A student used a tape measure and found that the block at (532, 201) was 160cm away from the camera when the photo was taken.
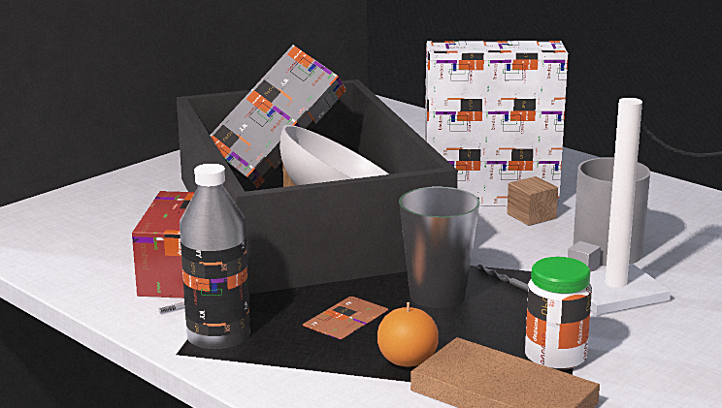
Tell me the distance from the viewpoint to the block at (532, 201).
160cm
